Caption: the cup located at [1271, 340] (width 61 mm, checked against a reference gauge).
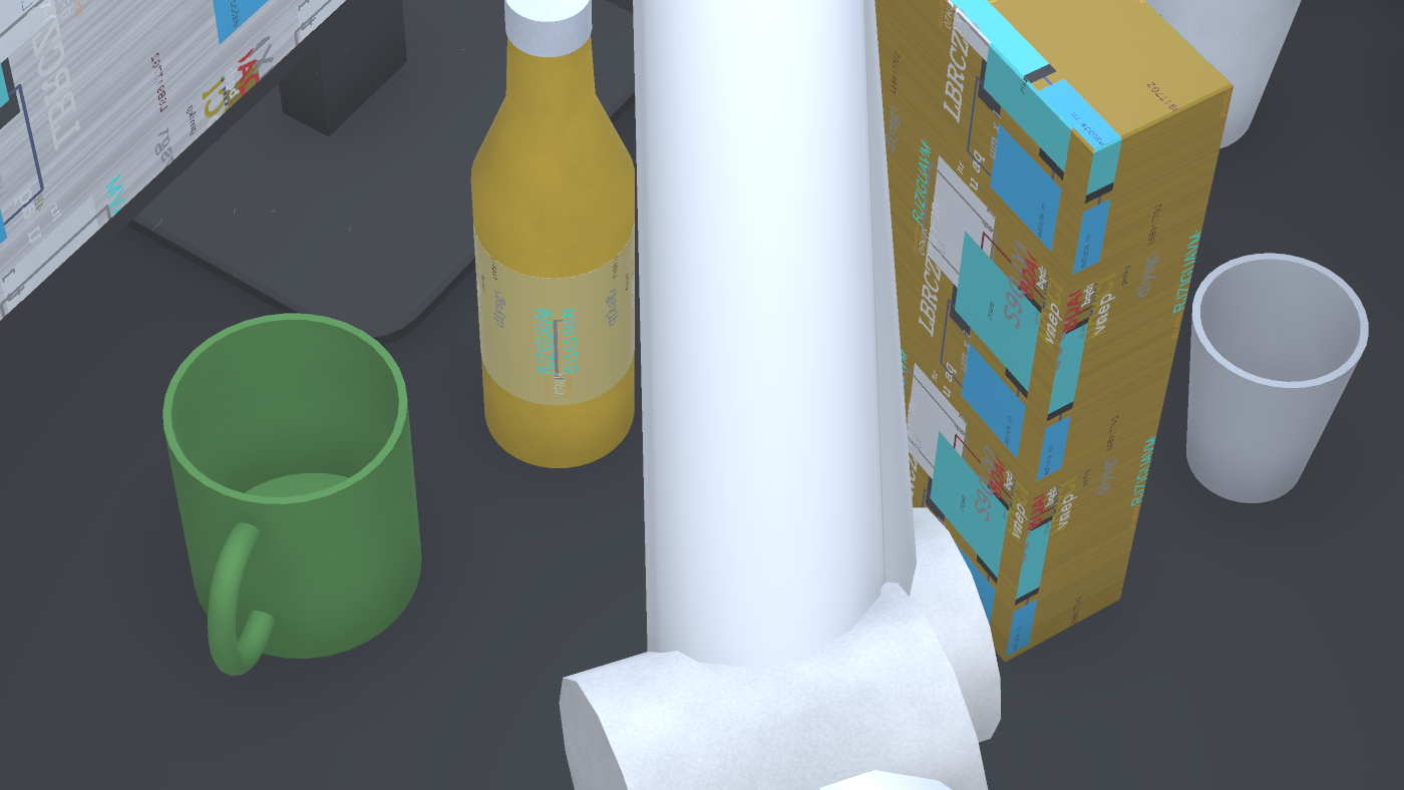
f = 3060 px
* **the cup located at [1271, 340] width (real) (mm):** 61
